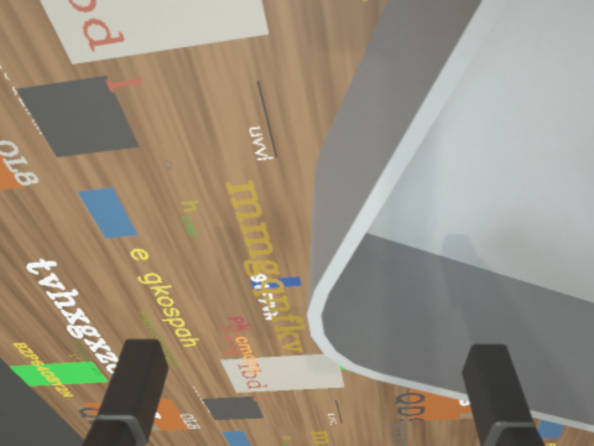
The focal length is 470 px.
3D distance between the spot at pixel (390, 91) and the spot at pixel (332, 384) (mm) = 208
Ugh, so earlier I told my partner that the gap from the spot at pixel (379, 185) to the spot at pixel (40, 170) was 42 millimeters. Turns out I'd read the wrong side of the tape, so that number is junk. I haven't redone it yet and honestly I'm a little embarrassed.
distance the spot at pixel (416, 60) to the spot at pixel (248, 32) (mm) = 68
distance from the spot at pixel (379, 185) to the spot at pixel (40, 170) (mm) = 145
